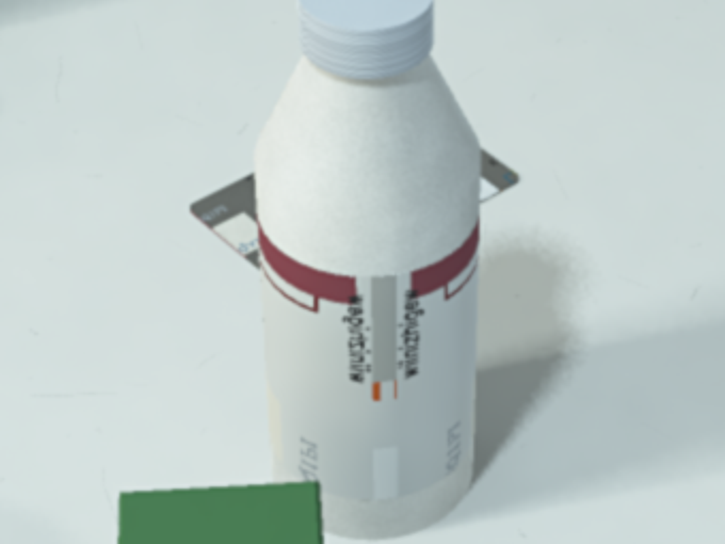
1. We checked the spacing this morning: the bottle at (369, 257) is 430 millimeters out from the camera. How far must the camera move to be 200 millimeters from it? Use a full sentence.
That comes to 230 millimeters.
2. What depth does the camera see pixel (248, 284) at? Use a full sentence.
Pixel (248, 284) is at a depth of 543 millimeters.
